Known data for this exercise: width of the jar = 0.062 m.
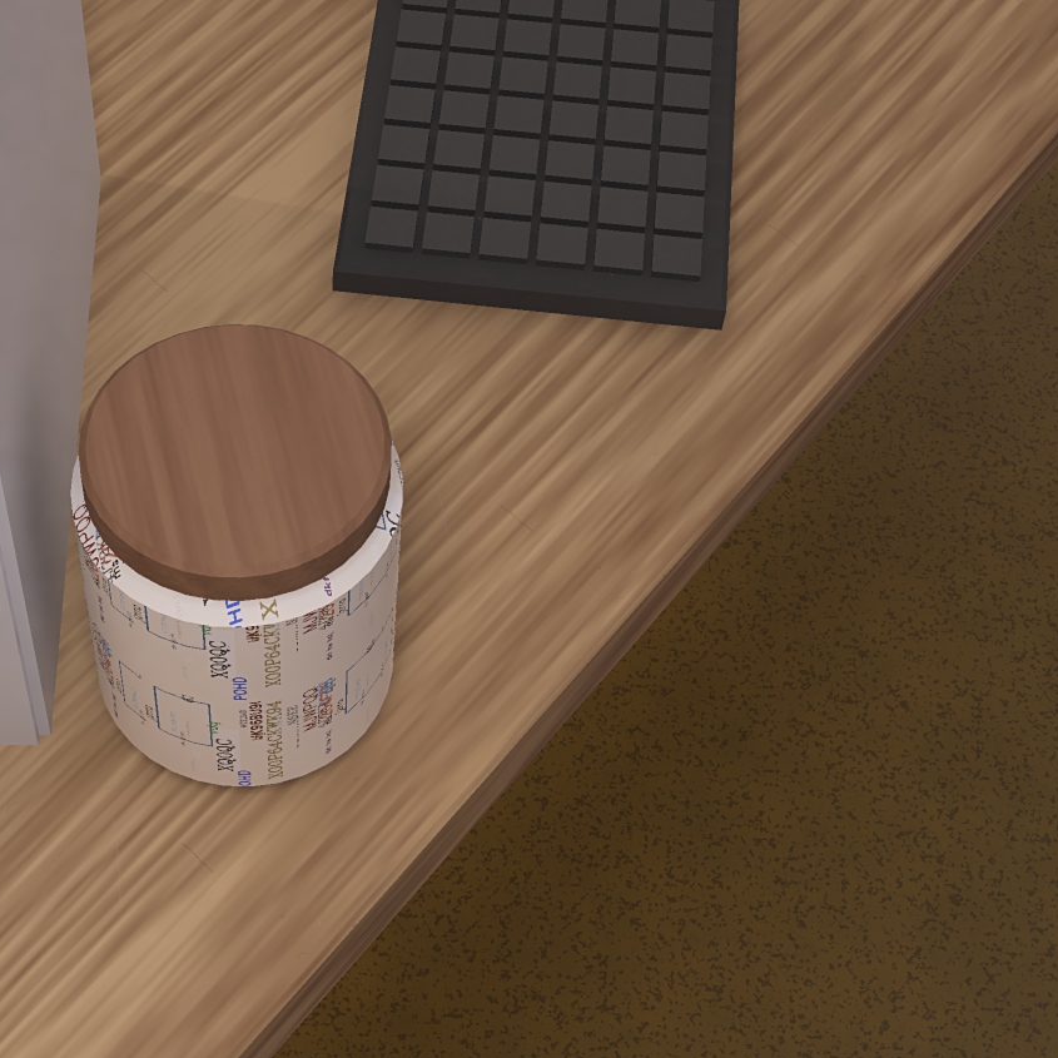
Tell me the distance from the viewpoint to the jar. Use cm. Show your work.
Physical span ~ 6.2 cm (as stated)
Opposite edges: (79, 555), (398, 555)
Apparent span = 398 - 79 = 319 px
Focal length ~ 2290 px
Depth = focal length * physical span / apparent span = 2290 * 6.2 / 319 = 44.5 cm
